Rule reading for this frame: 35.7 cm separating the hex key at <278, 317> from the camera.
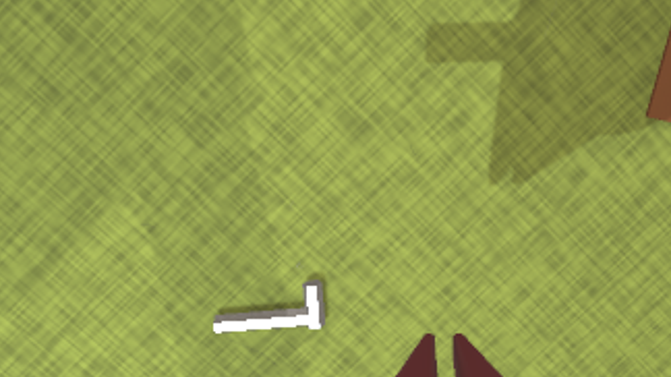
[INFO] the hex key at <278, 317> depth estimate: 35.7 cm
